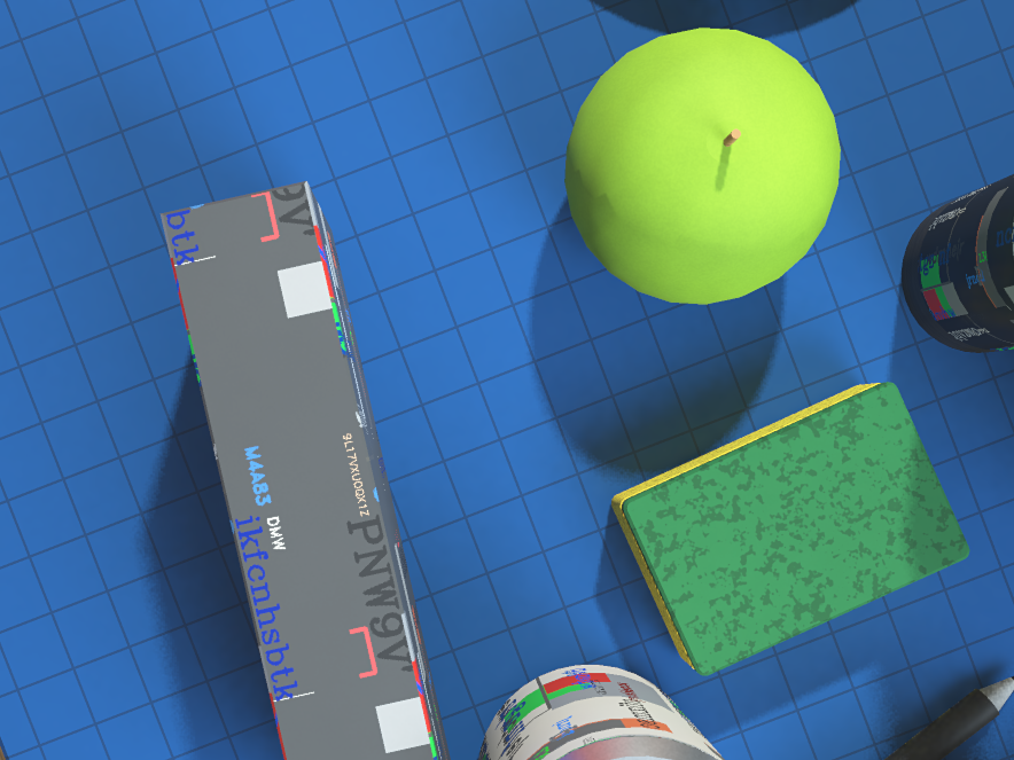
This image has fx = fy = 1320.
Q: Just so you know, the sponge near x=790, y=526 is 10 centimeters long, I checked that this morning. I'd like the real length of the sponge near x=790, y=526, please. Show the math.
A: Actual size ≈ 10.0 cm, as given
There's nothing to calculate: the length is 10.0 cm.
